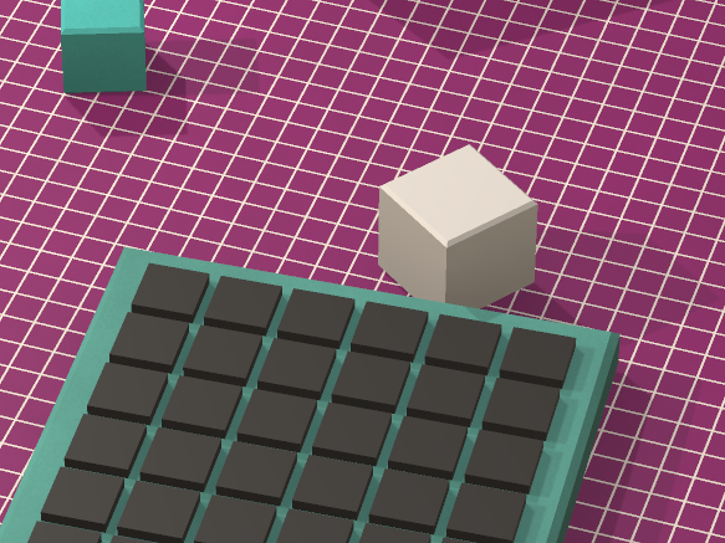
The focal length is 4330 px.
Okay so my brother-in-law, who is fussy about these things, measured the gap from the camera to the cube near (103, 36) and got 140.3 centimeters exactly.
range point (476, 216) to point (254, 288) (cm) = 7.2
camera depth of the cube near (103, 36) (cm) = 140.3
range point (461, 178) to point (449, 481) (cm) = 11.6
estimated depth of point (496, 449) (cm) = 126.8
